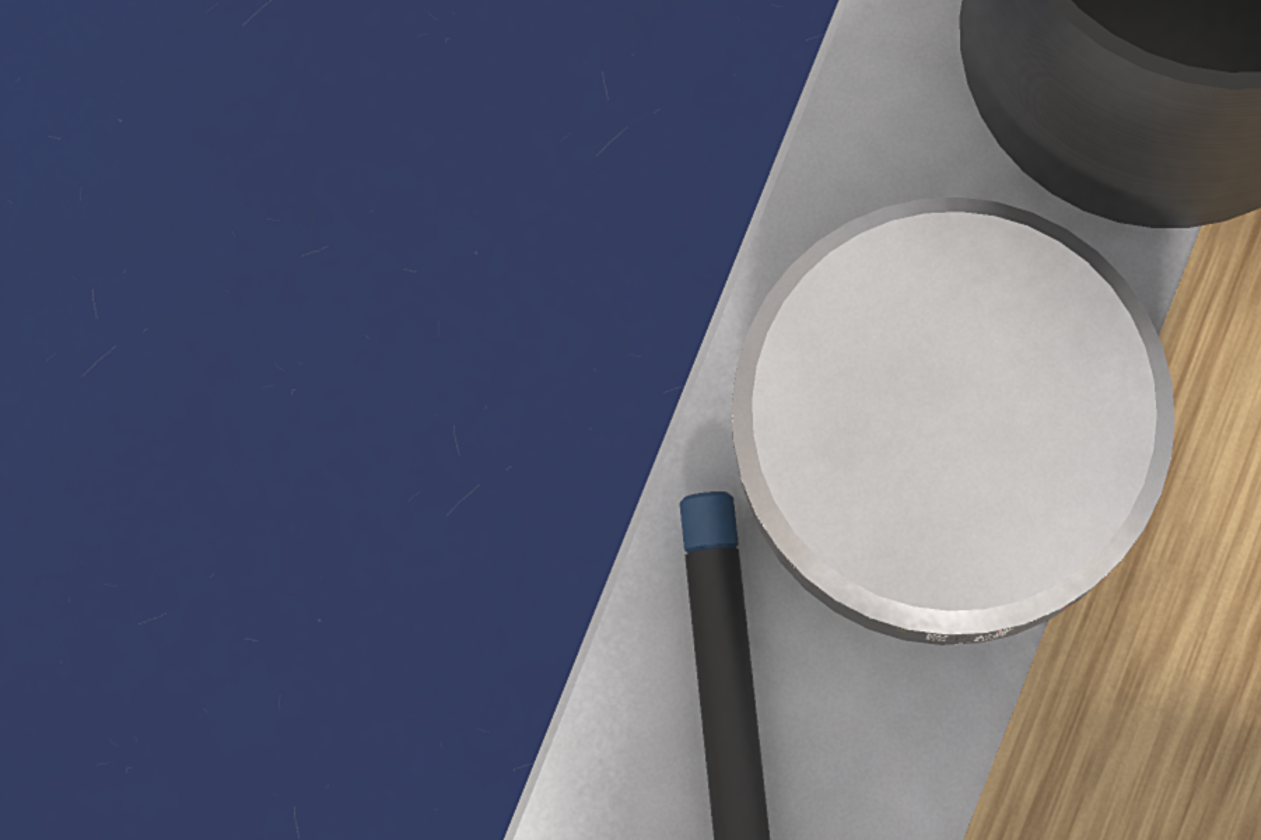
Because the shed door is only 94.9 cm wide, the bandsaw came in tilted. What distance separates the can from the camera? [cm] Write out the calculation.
Actual size ~ 8.5 cm
Opposite edges: (792, 576), (1106, 262)
Size in the image = sqrt((1106 - 792)**2 + (576 - 262)**2) = 444 px
Focal length ~ 2320 px
Depth = focal length * actual size / size in the image = 2320 * 8.5 / 444 = 44.4 cm
